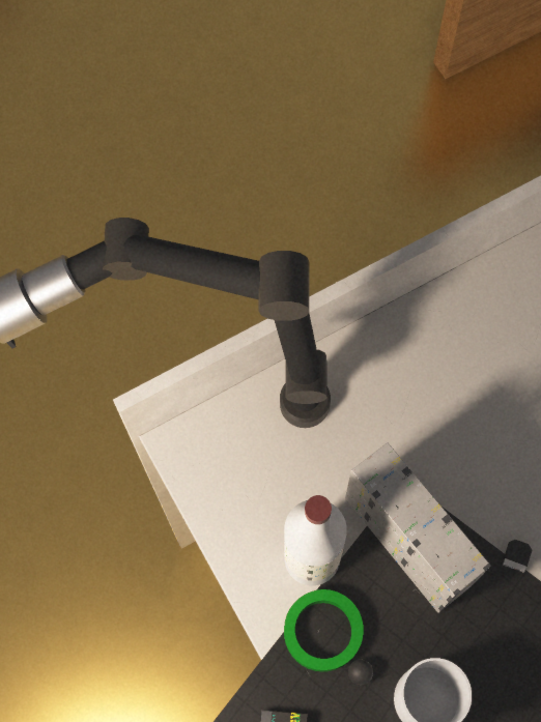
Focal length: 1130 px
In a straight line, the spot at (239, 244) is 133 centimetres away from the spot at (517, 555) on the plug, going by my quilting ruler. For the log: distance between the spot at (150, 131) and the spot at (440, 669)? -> 172 centimetres
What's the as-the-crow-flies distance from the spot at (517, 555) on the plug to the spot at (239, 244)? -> 133 centimetres
